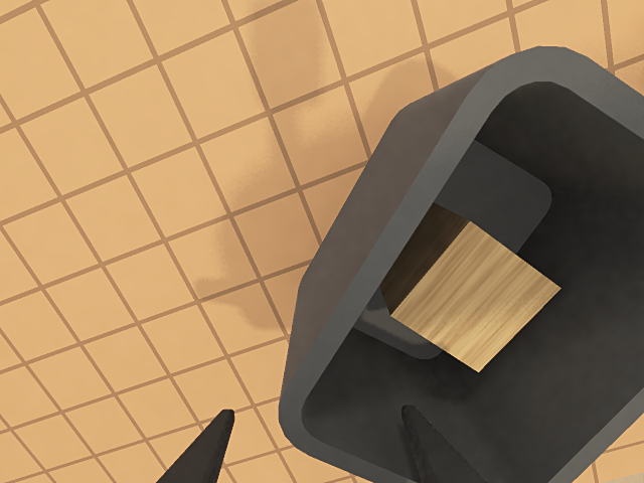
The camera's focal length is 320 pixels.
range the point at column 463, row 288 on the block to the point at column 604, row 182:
0.063m
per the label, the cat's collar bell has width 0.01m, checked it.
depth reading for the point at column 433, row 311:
0.131m
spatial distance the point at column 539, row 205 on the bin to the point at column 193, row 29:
0.19m
